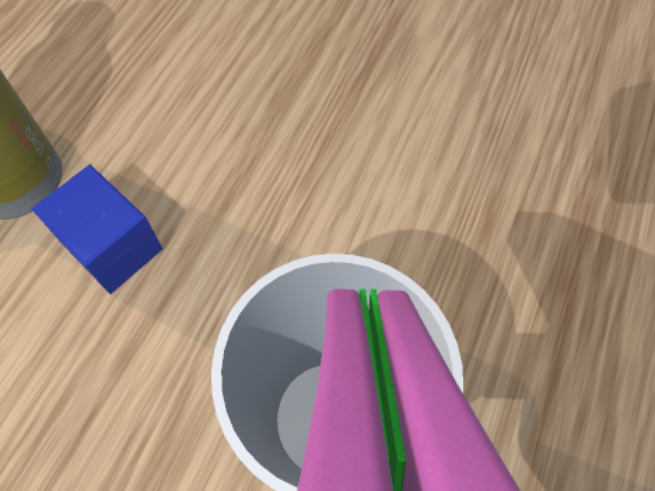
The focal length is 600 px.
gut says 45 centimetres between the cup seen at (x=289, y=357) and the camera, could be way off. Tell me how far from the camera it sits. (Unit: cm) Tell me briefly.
Roughly 25 centimetres from the viewpoint.
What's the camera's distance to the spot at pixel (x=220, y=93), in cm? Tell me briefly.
That's 34 centimetres.
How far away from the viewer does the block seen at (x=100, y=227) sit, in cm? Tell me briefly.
Approximately 26 centimetres.
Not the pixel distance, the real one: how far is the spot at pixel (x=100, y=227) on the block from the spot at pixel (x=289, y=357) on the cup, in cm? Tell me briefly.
The distance is about 10 centimetres.
